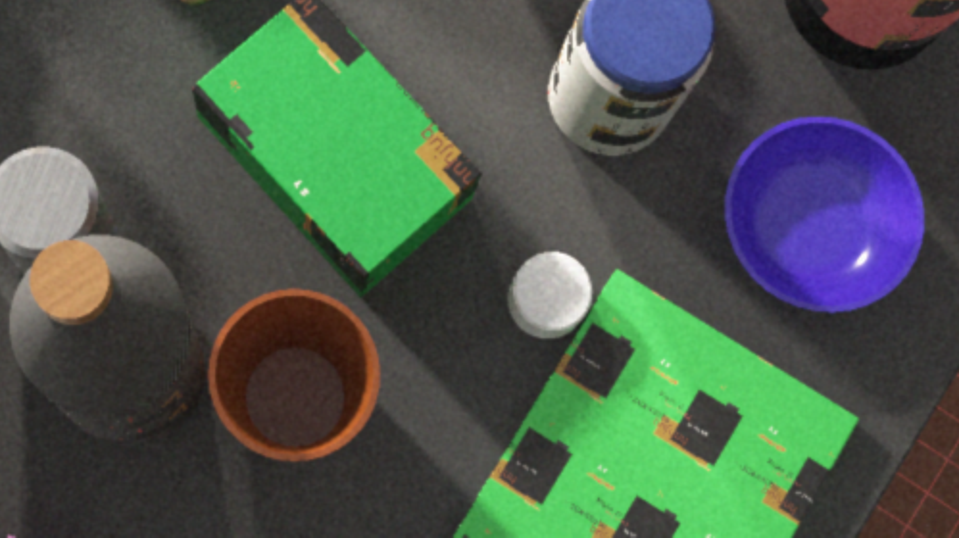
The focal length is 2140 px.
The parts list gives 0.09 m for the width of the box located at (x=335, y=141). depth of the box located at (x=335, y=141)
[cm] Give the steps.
True span ≈ 9.0 cm (from the question)
Endpoints: (272, 197), (396, 85)
Span in pixels = √((396 - 272)² + (197 - 85)²) = 167 px
Depth = focal length · true span / span in pixels = 2140 · 9.0 / 167 = 115.3 cm
